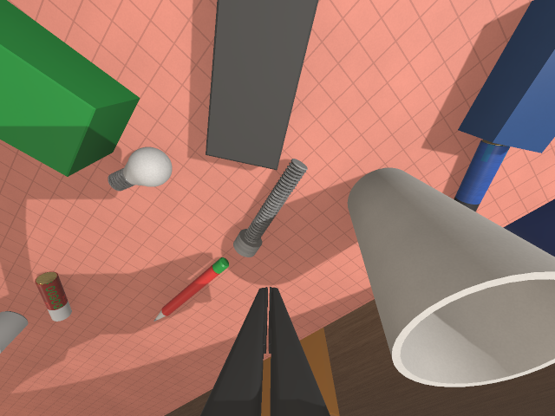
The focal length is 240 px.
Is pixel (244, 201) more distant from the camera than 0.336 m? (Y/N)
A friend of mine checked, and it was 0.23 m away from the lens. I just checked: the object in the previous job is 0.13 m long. N
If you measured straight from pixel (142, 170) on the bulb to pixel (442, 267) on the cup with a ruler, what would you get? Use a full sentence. As the crow flies, pixel (142, 170) on the bulb to pixel (442, 267) on the cup is 0.197 m.
